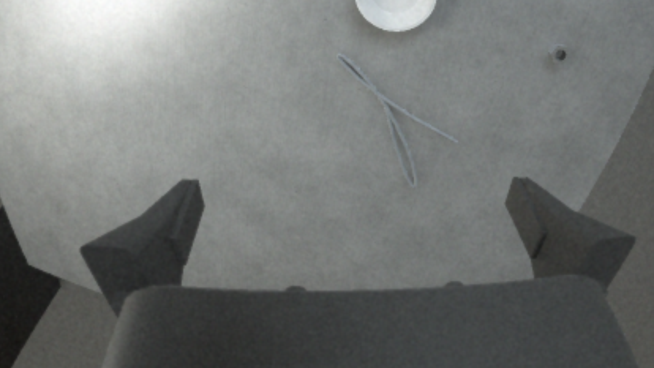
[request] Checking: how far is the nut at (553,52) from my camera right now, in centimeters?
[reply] 36 cm
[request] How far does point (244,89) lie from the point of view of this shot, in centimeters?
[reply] 44.2 cm
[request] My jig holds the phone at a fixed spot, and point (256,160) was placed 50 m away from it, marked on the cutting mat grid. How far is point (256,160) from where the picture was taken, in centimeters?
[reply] 50 m can't be right. It looks like about 49.6 cm.
